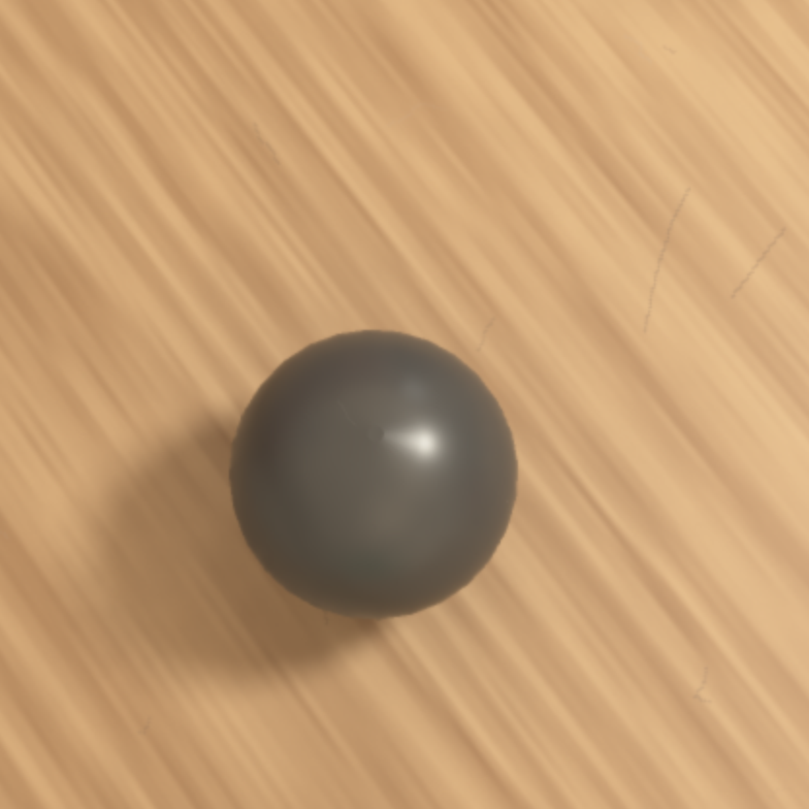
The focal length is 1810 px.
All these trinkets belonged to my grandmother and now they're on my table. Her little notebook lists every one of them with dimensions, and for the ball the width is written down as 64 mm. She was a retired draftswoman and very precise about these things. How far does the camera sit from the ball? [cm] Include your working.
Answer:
Physical size ≈ 6.4 cm, as given
Edges: (229, 474), (517, 474)
Size in the image = 517 − 229 = 288 px
Distance = focal length × physical size ÷ size in the image = 1810 × 6.4 ÷ 288 = 40.2 cm
